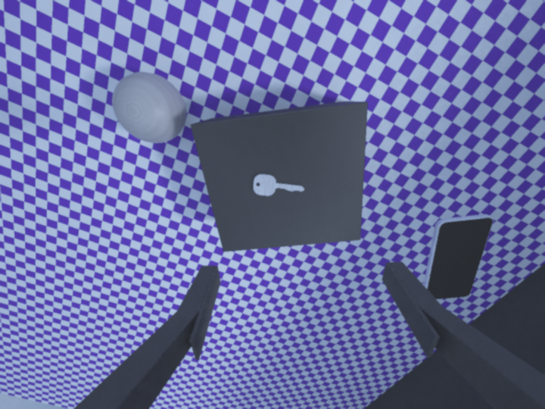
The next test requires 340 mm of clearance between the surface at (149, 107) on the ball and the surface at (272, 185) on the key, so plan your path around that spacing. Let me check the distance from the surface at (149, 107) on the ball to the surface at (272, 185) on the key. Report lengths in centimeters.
13.1 centimetres
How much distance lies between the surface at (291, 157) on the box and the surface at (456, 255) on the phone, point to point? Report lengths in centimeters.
30.7 centimetres
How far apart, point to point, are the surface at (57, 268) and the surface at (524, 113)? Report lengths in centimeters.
68.3 centimetres
